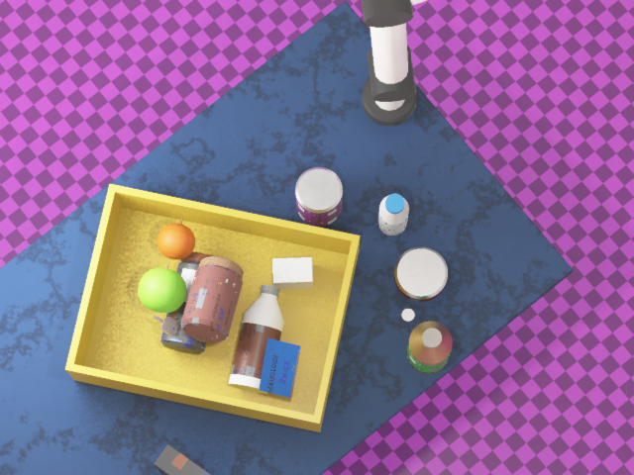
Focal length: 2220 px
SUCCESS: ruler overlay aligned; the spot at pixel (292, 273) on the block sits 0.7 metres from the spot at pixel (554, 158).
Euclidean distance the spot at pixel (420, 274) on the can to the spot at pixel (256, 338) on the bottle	0.2 metres
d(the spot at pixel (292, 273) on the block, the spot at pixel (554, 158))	0.7 metres
